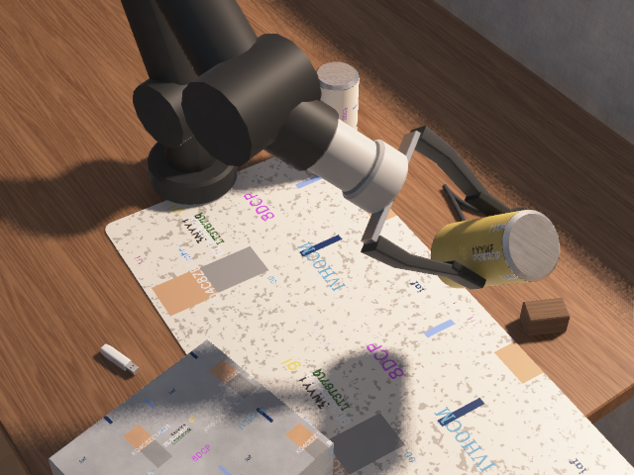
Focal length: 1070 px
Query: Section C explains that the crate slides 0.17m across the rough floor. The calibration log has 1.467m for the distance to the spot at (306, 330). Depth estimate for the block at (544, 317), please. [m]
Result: 1.441
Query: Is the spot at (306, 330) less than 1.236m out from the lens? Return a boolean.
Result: False
